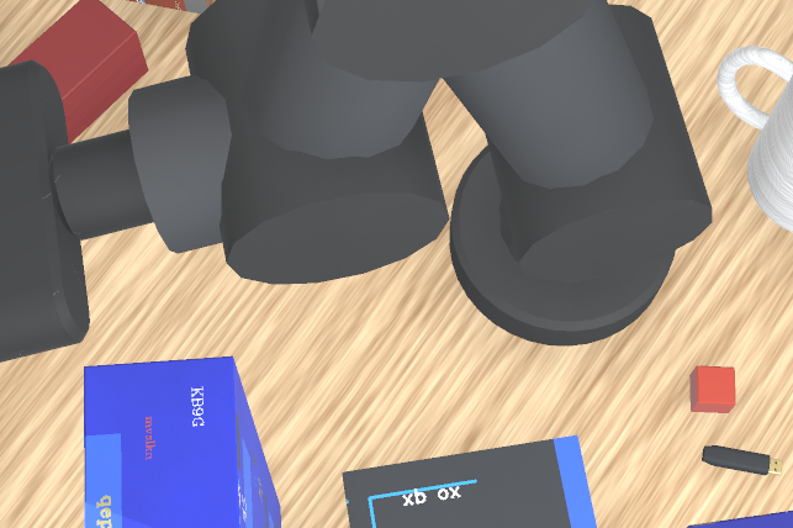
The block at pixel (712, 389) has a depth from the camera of 801 mm.
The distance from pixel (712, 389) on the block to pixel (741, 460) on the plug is 40 mm.
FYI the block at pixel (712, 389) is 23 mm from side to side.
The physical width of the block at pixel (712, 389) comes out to 23 mm.
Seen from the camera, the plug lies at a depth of 801 mm.
